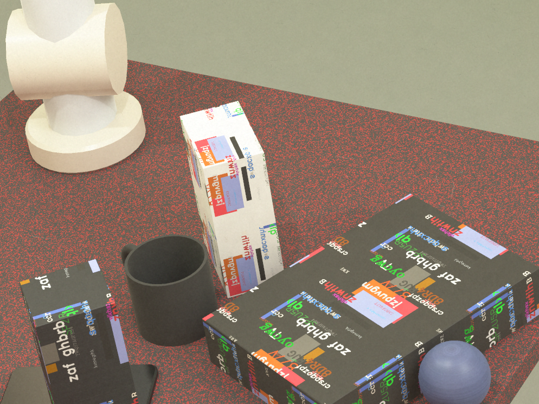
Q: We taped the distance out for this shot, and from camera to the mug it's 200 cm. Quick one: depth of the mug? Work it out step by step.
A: Distance = 200.0 cm (given)
No estimate is needed, so the answer is 200.0 cm.
